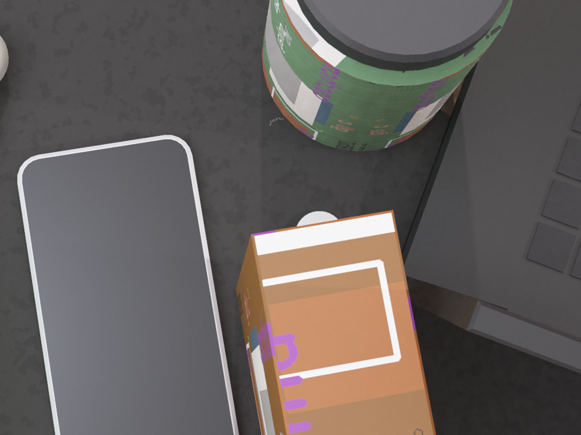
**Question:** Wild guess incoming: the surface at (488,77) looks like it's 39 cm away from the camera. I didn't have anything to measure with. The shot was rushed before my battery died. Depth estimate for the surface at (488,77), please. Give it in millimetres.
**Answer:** about 564 millimeters

